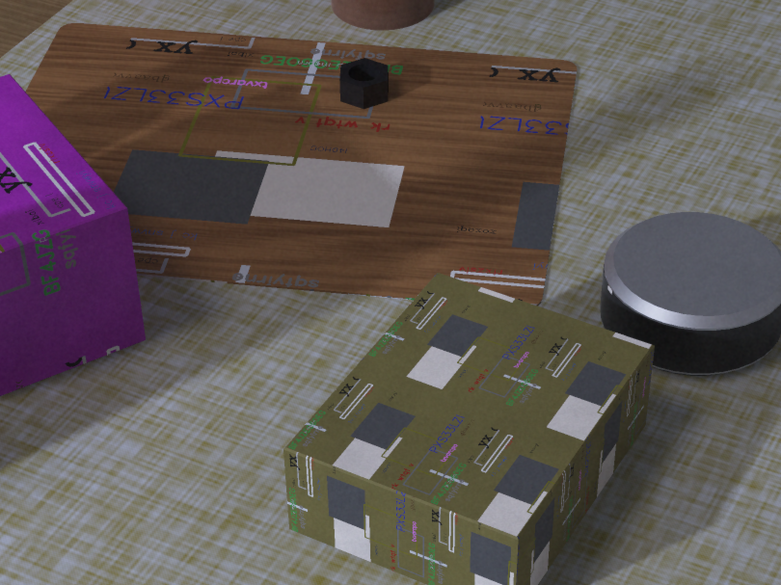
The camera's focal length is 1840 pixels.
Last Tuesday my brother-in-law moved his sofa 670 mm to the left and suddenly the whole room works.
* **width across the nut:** 26 mm
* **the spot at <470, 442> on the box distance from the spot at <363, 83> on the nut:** 319 mm
